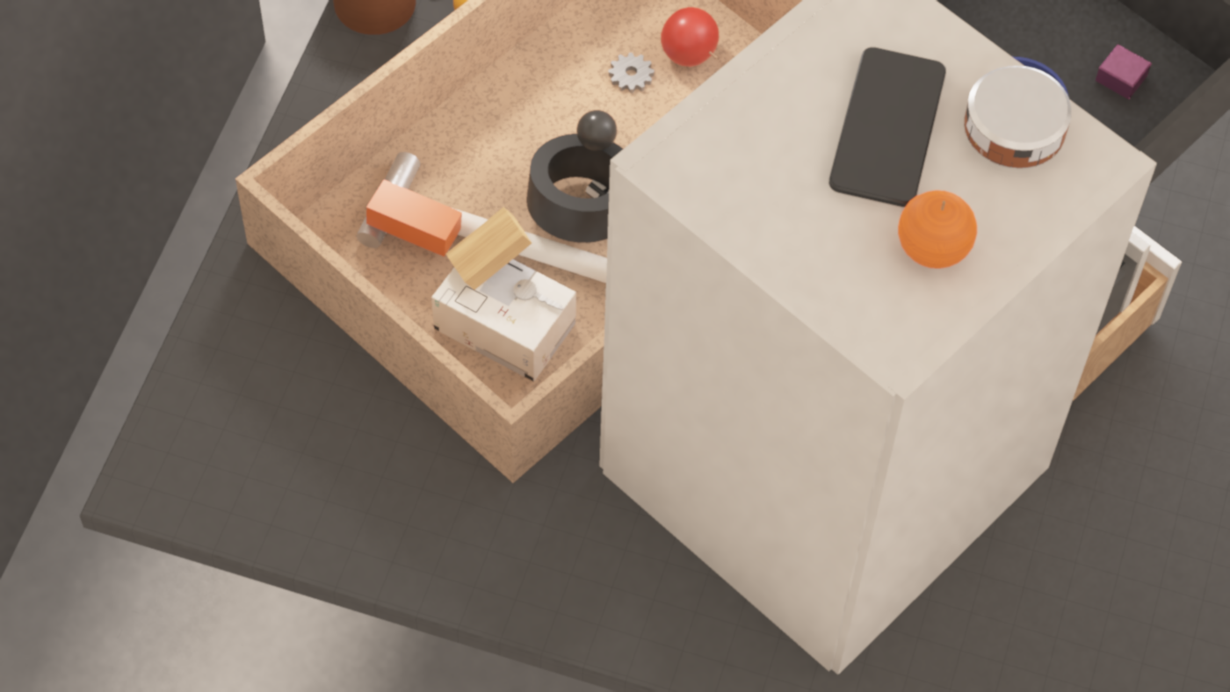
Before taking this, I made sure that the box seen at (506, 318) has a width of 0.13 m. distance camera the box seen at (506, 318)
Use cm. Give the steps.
Physical size ≈ 13.0 cm (as stated)
Endpoints: (445, 278), (562, 341)
Size in the image = sqrt((562 - 445)^2 + (341 - 278)^2) = 133 px
Focal length ≈ 2570 px
Distance = focal length * physical size / size in the image = 2570 * 13.0 / 133 = 251.2 cm
